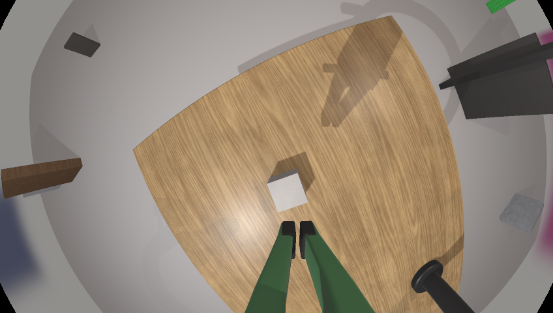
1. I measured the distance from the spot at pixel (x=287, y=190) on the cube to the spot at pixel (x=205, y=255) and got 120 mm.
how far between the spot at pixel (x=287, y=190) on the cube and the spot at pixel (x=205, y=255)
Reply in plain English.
Taking depth into account, the spot at pixel (x=287, y=190) on the cube and the spot at pixel (x=205, y=255) are 120 mm apart.
